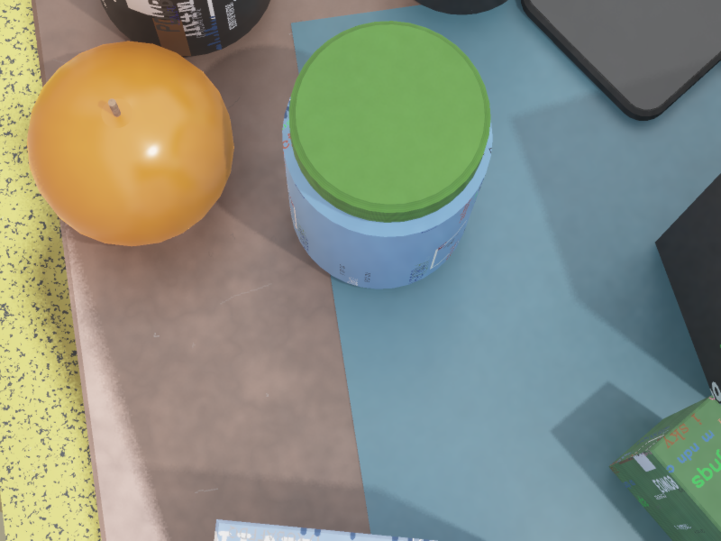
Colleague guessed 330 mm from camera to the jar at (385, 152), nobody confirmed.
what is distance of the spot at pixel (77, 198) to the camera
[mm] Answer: 440 mm
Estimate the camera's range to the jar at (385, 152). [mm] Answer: 393 mm
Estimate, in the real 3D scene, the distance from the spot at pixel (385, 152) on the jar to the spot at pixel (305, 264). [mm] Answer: 105 mm
